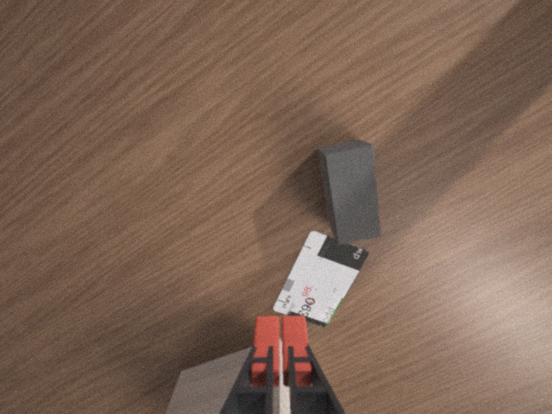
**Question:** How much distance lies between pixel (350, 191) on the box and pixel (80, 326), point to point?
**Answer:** about 27.5 cm

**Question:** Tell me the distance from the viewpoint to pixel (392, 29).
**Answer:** about 17.6 cm

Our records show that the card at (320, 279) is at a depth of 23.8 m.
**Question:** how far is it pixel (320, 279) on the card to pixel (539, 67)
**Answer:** about 21.5 cm

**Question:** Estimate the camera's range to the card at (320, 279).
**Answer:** 23.8 m can't be right. It looks like about 23.8 cm.

